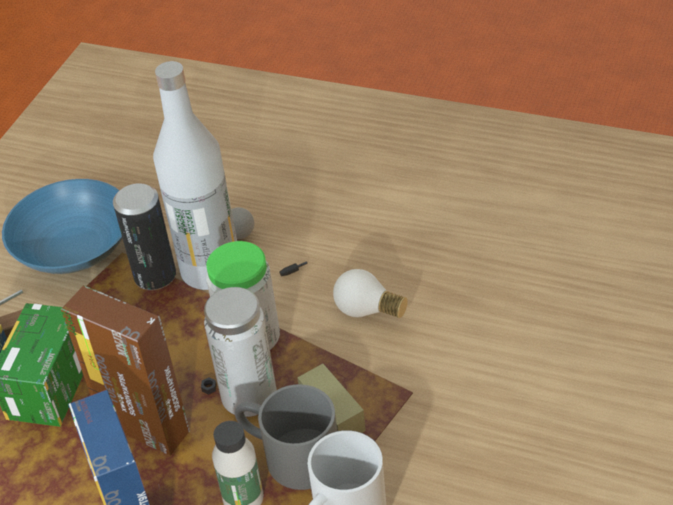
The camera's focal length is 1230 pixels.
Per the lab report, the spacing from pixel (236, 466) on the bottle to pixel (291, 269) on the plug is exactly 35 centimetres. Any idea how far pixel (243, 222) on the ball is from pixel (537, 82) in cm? 176 cm
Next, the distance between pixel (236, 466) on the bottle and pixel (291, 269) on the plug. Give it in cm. 35 cm
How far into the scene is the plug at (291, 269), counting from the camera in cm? 149.5 cm
